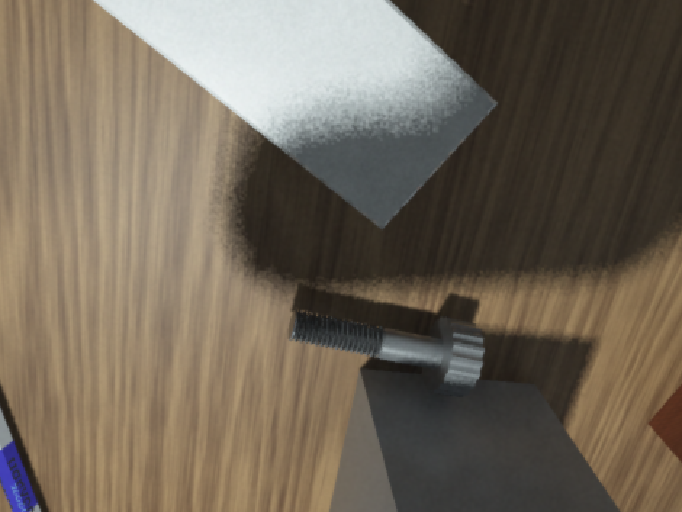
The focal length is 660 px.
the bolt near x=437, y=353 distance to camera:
20.2 cm
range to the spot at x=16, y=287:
19.5 cm
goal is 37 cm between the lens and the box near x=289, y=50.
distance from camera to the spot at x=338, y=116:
14.4 cm
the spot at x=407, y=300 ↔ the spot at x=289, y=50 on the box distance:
10 cm
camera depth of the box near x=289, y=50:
13.7 cm
